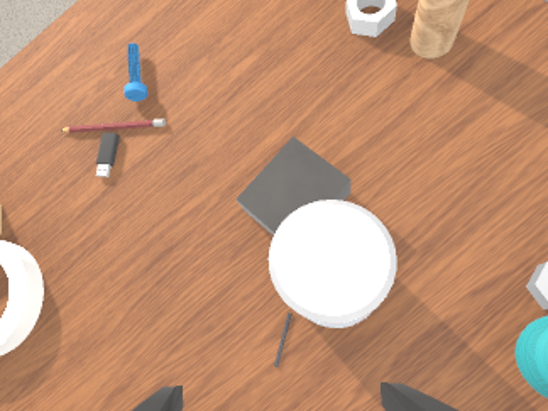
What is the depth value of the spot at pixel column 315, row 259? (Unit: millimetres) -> 269 millimetres
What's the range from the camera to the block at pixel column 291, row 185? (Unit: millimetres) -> 364 millimetres
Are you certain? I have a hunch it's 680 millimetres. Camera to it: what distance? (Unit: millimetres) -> 364 millimetres
